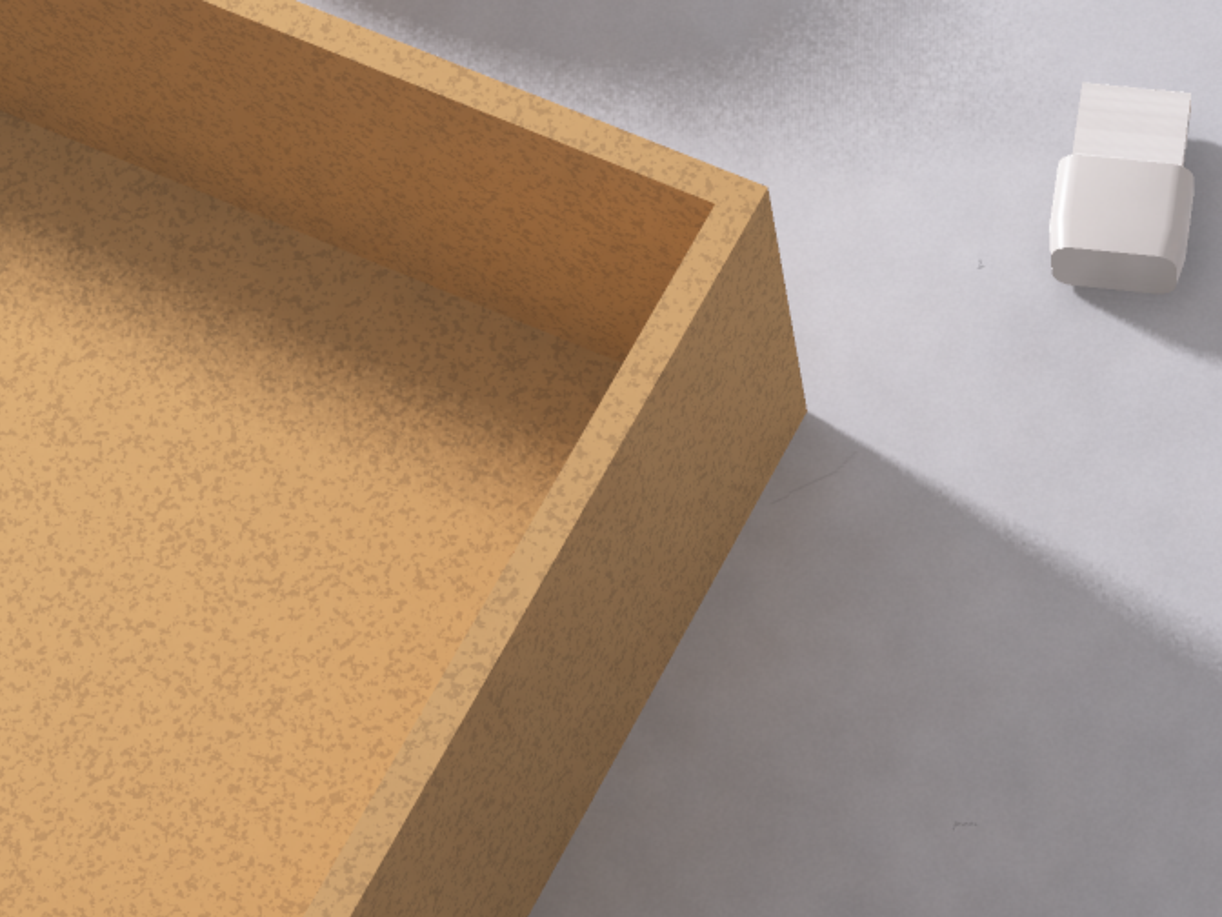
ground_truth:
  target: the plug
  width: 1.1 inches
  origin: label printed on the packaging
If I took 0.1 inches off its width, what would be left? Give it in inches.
It works out to 1 inch.
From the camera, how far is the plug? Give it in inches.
That's 29.4 inches.
